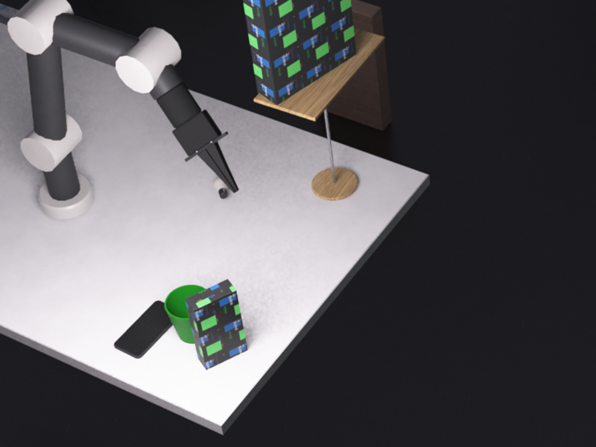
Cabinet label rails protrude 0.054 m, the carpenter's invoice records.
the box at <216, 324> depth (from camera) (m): 3.4
